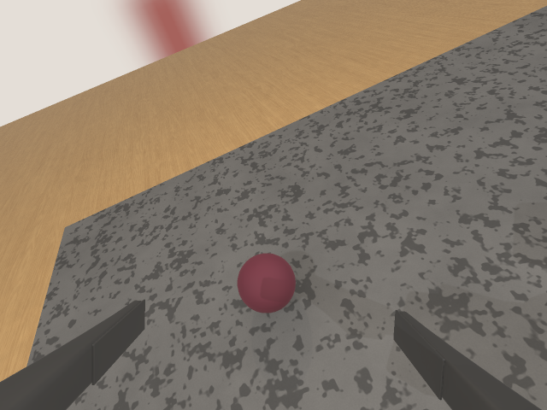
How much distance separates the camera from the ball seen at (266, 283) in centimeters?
I'd estimate 21 centimeters.
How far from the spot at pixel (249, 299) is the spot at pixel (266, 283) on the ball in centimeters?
Roughly 1.7 centimeters in a straight line.
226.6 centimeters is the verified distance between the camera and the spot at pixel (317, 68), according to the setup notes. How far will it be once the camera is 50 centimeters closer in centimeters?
That would be 176.6 centimeters.
